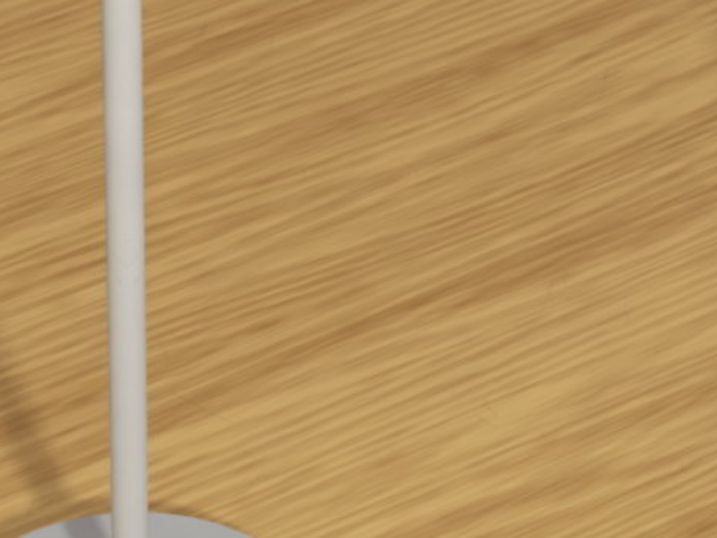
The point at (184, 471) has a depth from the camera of 1.095 m.
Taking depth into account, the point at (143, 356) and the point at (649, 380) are 0.221 m apart.
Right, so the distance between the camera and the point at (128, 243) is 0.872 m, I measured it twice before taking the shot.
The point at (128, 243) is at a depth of 0.872 m.
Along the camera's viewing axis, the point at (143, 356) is 0.893 m out.
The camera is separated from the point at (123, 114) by 0.852 m.
